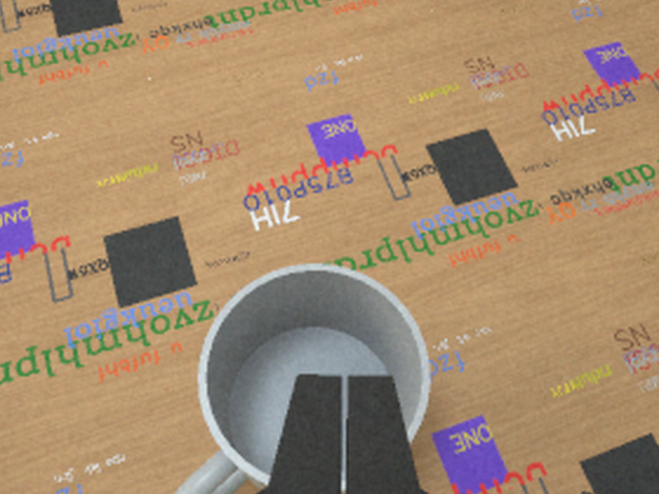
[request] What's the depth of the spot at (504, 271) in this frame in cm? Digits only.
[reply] 35
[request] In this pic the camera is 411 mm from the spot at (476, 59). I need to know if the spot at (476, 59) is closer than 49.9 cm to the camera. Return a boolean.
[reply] True
